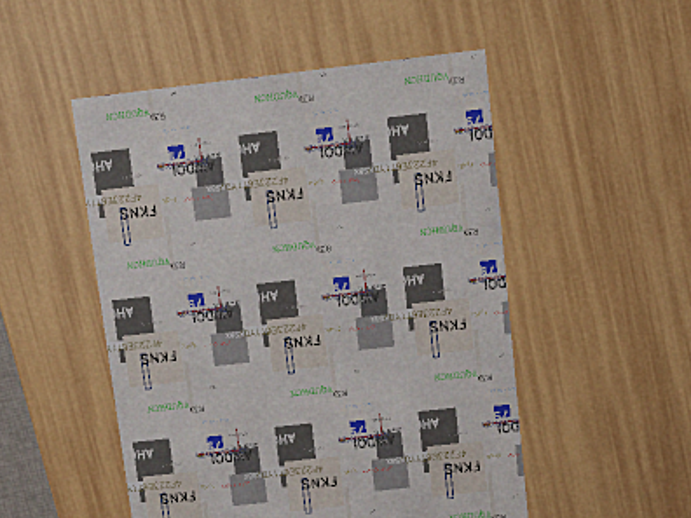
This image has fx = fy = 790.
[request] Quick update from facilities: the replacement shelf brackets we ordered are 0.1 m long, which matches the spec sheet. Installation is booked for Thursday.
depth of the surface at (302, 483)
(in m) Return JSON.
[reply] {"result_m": 0.412}
